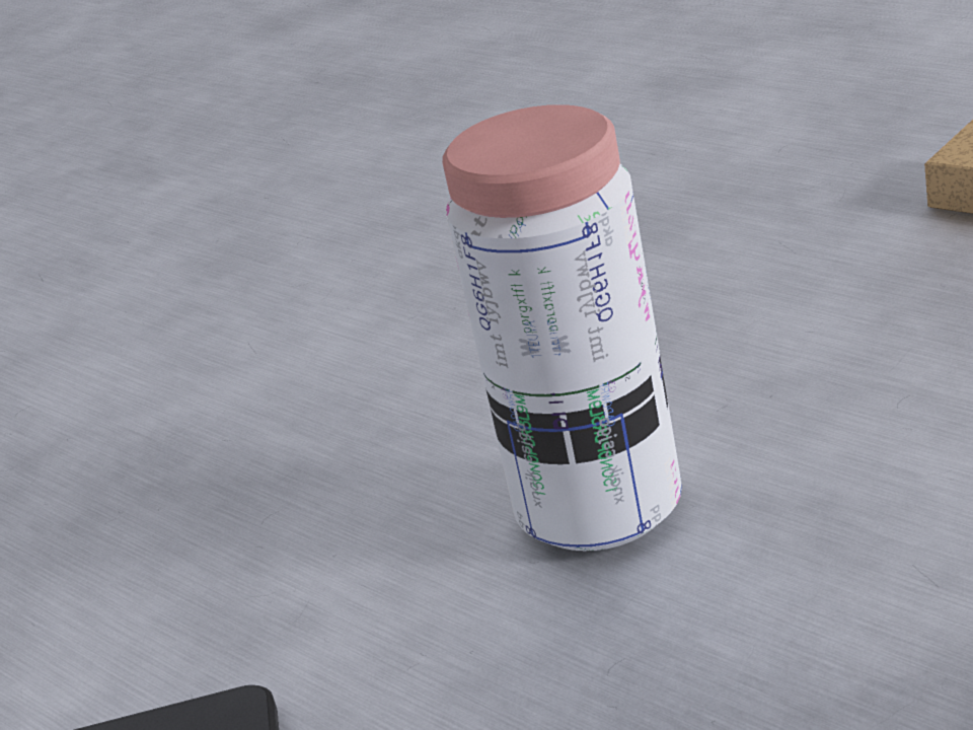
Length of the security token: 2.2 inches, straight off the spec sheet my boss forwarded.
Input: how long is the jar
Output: around 6.1 inches
